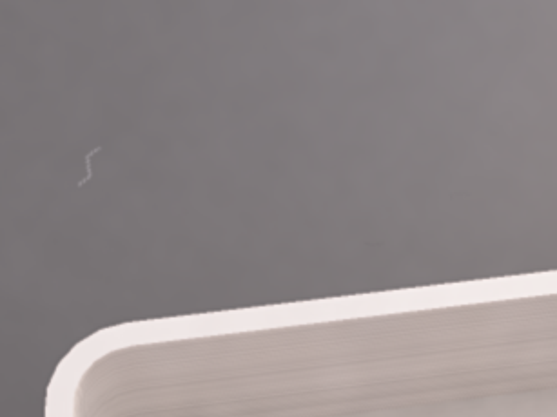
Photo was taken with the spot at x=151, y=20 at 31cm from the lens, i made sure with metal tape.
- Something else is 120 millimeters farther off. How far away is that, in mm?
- 430 millimeters.
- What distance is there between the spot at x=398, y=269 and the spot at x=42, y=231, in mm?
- 95 millimeters.
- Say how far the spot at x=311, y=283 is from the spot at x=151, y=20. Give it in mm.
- 105 millimeters.
